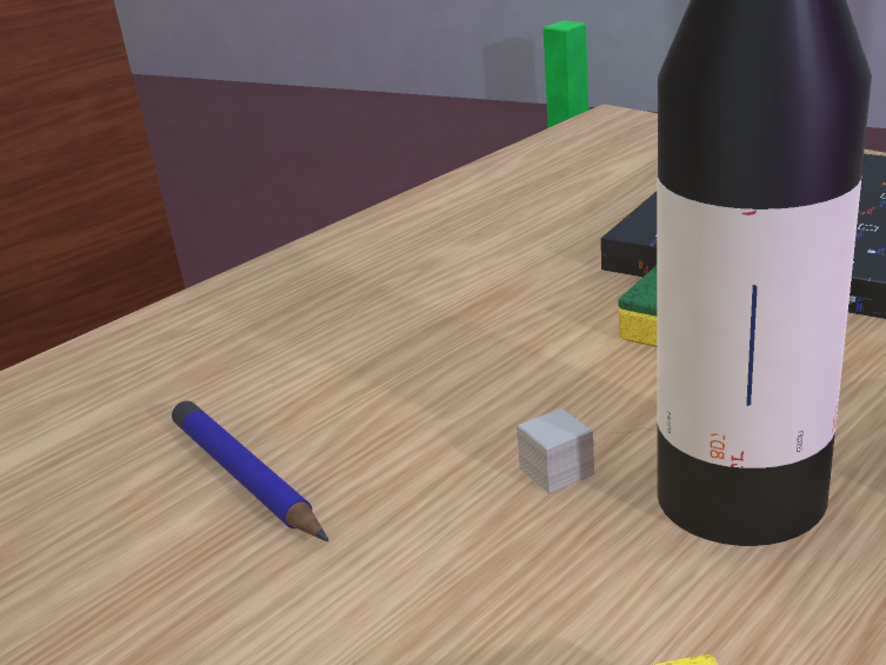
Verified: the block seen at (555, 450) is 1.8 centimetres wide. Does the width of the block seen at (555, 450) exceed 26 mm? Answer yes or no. no
